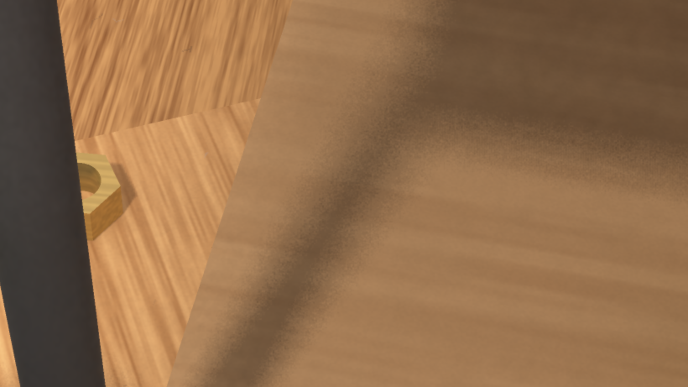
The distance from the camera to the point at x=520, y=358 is 11.1 in.
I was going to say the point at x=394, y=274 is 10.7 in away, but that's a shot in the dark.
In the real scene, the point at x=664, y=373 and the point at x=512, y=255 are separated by 1.5 in, point to point.
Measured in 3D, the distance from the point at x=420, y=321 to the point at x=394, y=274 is 0.5 in.
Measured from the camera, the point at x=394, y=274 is 11.6 in away.
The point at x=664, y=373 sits 11.1 in from the camera.
